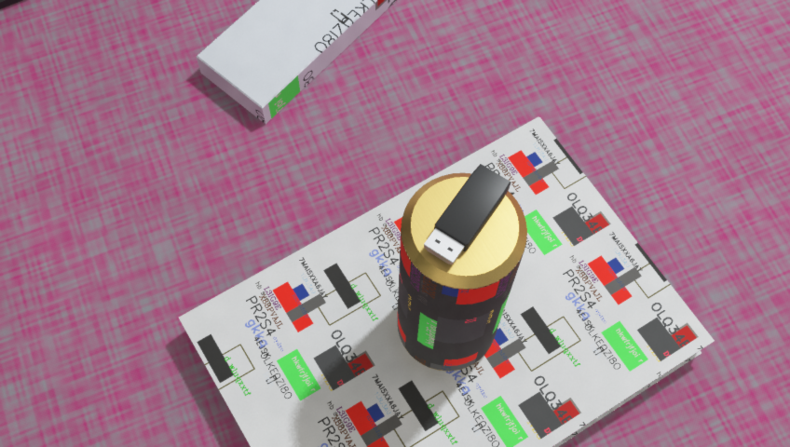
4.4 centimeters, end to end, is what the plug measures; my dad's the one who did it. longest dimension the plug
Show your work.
Real size ≈ 4.4 cm (as stated)
Answer: 4.4 cm
